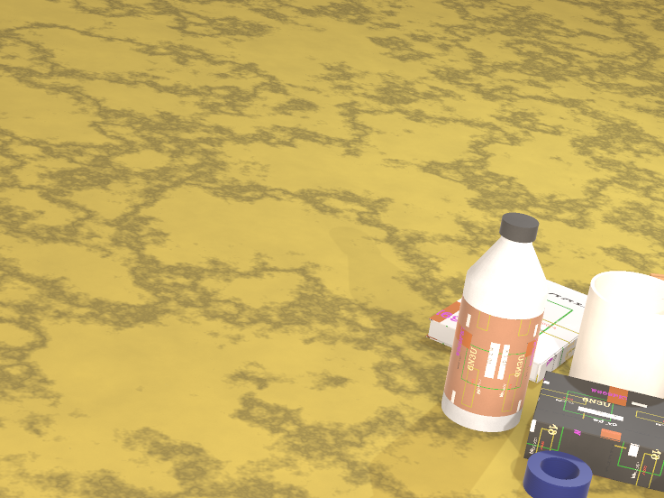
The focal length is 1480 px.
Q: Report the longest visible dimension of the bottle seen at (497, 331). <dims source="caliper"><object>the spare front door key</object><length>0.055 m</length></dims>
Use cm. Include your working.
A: Distance from the camera ≈ 120.4 cm
Endpoints: (475, 430), (522, 214)
Apparent span = √((522 − 475)² + (430 − 214)²) = 221 px
True span = distance from the camera × apparent span / focal length = 120.4 × 221 / 1480 = 18.0 cm
